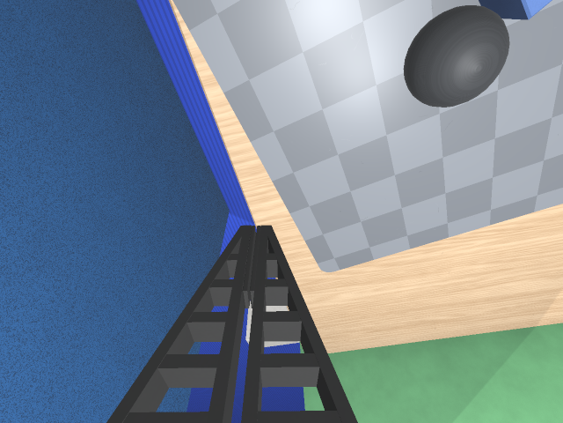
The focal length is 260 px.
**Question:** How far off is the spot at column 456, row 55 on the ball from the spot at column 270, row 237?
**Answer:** 177 mm

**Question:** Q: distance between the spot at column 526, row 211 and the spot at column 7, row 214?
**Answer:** 624 mm

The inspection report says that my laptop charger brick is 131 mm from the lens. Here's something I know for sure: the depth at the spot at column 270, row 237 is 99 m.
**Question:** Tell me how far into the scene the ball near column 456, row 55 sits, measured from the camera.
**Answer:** 171 mm

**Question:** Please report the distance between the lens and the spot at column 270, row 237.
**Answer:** It looks closer to 99 mm, so I'd double-check that 99 m.

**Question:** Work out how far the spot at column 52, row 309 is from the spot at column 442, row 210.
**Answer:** 502 mm

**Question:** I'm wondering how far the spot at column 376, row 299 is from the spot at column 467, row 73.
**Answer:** 362 mm

